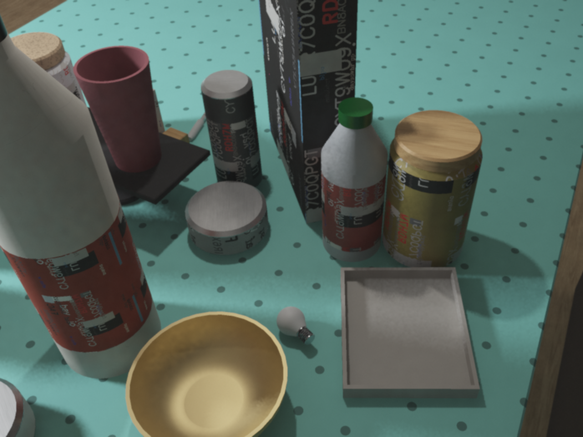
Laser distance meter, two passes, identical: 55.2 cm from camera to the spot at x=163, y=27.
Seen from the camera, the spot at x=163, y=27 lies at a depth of 55.2 cm.
